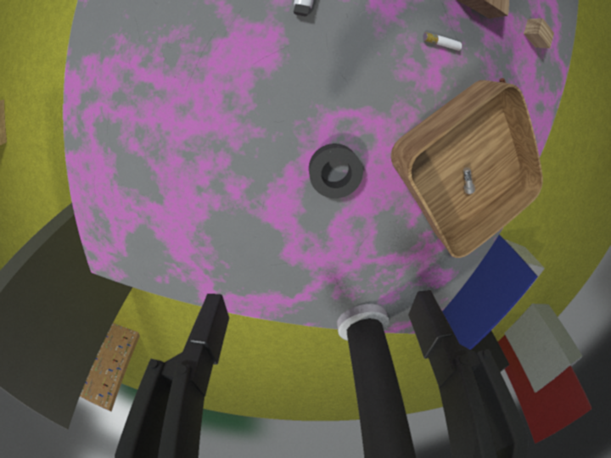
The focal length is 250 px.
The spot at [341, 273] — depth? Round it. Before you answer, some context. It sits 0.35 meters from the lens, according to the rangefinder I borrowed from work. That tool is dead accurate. 0.35 meters
